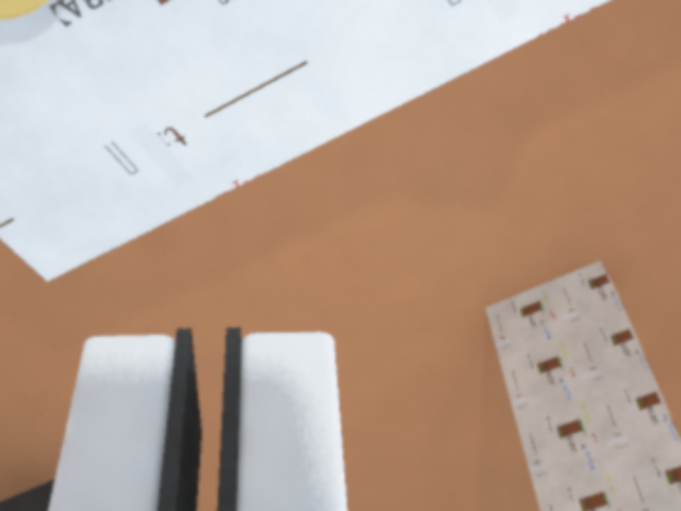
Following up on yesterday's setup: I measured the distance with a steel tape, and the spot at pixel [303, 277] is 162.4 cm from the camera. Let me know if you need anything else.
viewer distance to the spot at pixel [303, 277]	162.4 cm
